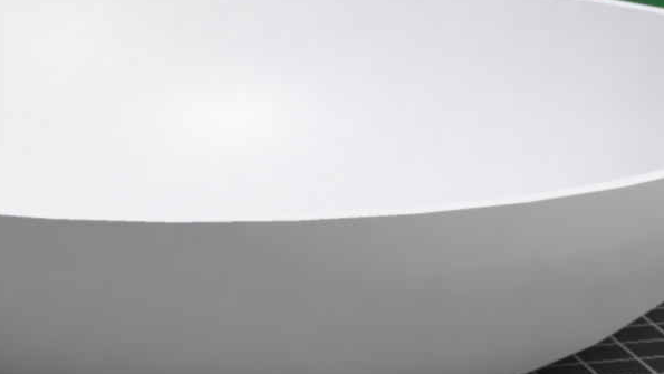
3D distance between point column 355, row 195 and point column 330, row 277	134 mm
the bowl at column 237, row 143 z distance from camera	552 mm
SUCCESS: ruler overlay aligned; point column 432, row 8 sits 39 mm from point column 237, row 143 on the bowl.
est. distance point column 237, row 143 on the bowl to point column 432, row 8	39 mm
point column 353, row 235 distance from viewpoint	402 mm
